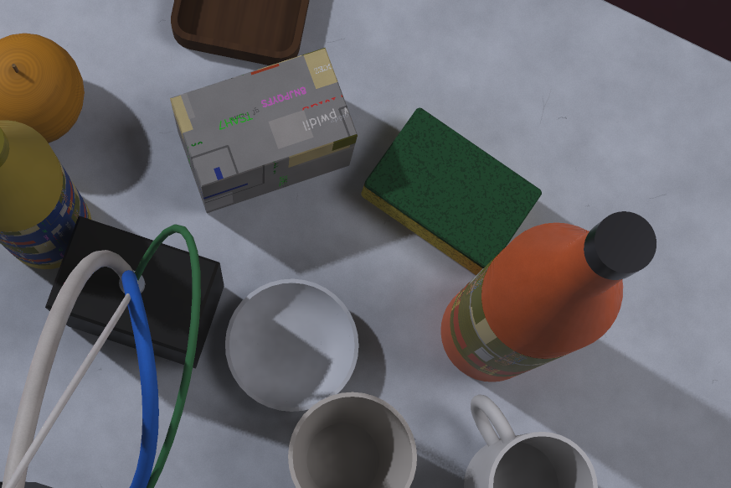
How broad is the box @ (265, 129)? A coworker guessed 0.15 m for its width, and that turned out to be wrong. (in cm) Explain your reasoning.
Distance from the camera ≈ 74.2 cm
Opposite edges: (187, 156), (345, 103)
Size in pixels = √((345 - 187)² + (156 - 103)²) = 167 px
Focal length ≈ 1070 px
Actual size = distance from the camera · size in pixels / focal length = 74.2 · 167 / 1070 = 11.6 cm
